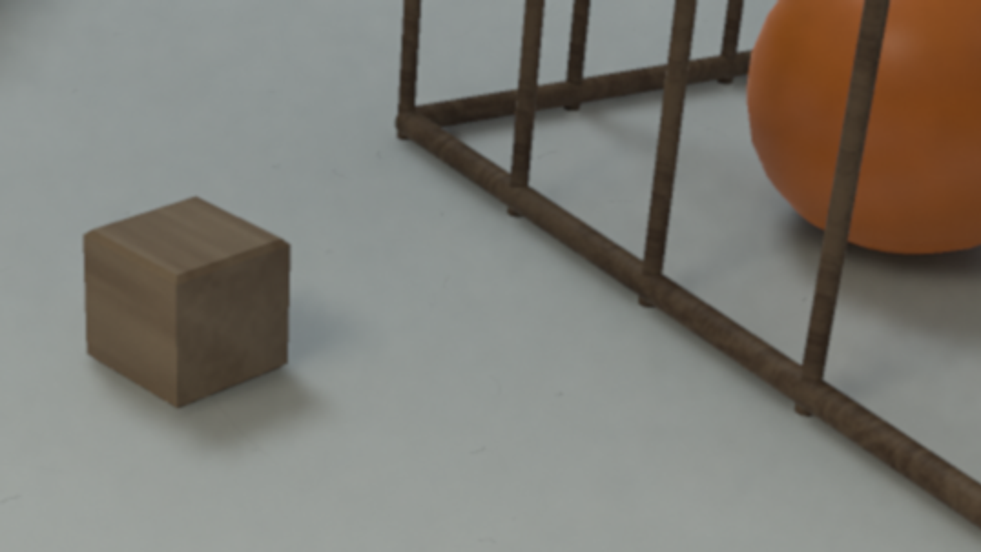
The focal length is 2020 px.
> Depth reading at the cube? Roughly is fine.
around 0.35 m
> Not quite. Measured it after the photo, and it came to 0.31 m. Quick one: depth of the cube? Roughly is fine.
0.31 m
